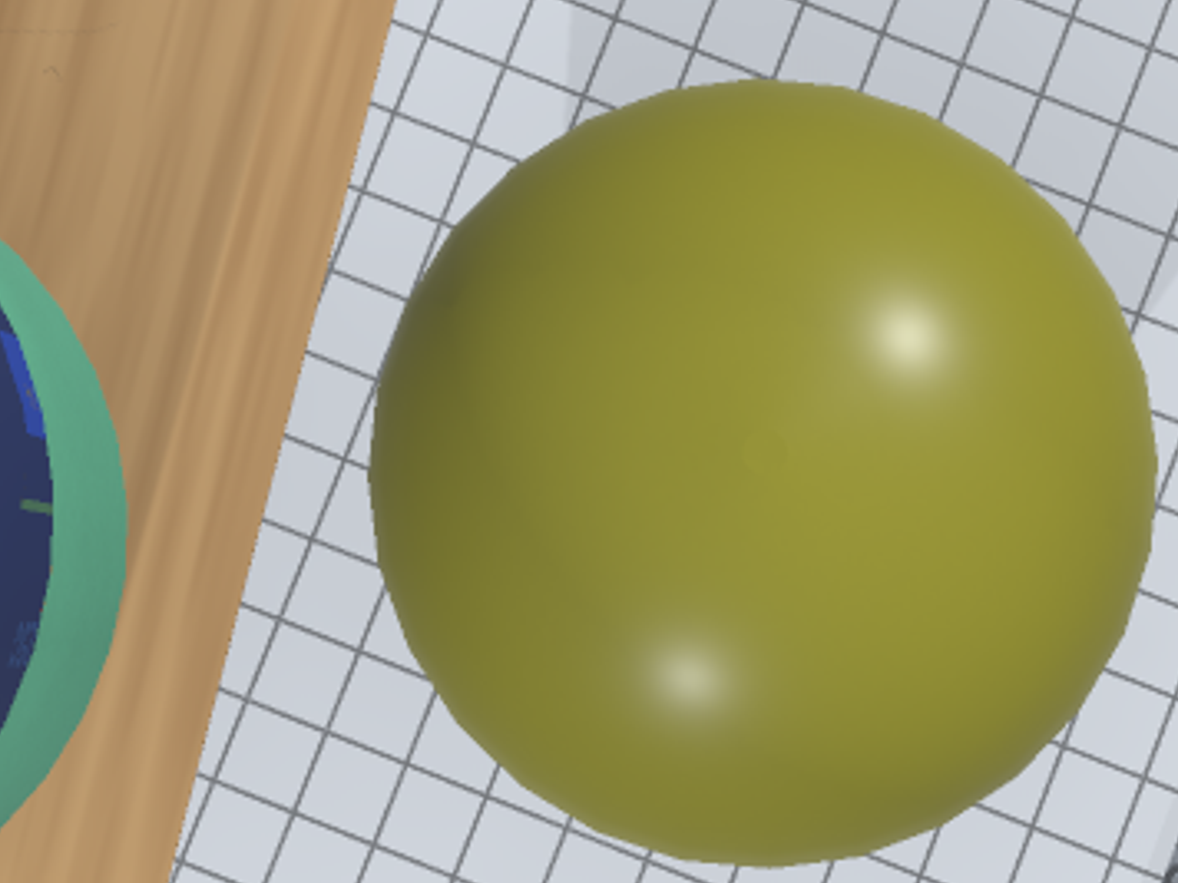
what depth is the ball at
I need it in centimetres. Roughly 30 cm
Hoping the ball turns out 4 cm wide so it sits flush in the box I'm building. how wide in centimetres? Roughly 6.4 cm
